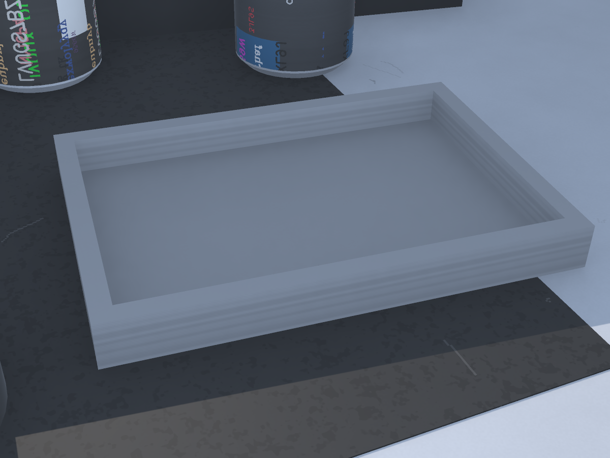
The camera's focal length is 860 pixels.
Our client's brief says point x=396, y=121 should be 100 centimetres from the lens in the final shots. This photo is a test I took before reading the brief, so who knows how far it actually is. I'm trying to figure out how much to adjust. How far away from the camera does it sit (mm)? Approx. 334 mm.
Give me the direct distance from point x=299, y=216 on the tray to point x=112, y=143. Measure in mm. Approx. 73 mm.
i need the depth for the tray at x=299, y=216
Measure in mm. Approx. 281 mm.
